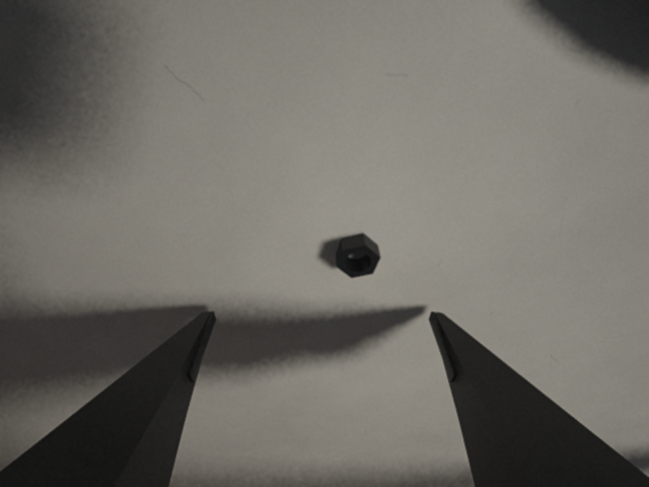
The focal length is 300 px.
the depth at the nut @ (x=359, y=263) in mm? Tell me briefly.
103 millimeters, roughly.
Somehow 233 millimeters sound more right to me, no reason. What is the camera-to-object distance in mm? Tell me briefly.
Maybe 103 millimeters.
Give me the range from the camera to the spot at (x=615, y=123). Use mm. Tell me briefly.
I'd estimate 77 millimeters.
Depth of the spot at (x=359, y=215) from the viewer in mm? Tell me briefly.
Depth: 95 millimeters.
